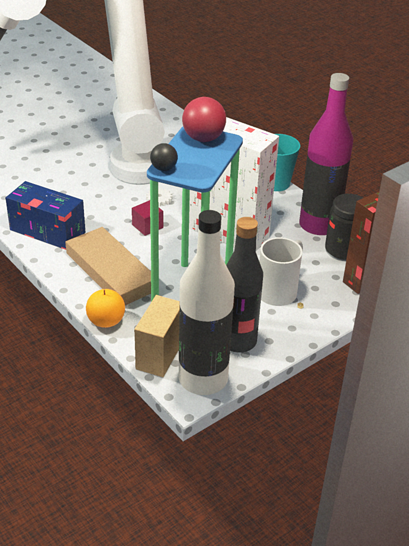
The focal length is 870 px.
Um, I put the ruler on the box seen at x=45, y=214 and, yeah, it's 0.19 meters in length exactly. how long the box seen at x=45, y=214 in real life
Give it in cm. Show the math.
True span = 19.0 cm (as stated)
Answer: 19.0 cm
